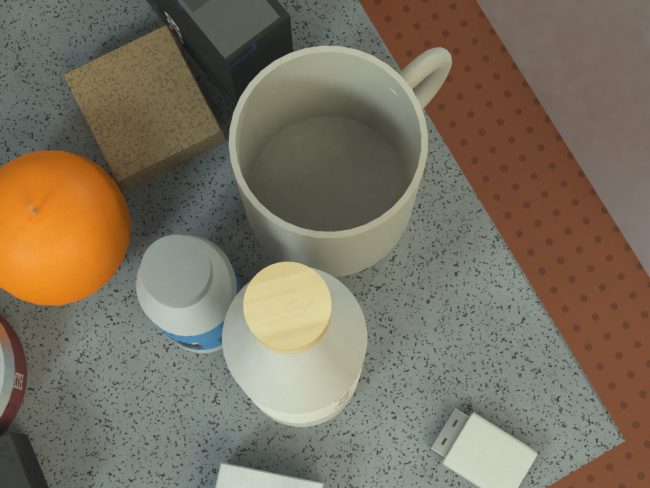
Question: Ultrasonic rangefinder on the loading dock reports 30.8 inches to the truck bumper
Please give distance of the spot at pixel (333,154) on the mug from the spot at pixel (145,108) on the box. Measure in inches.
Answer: 4 inches

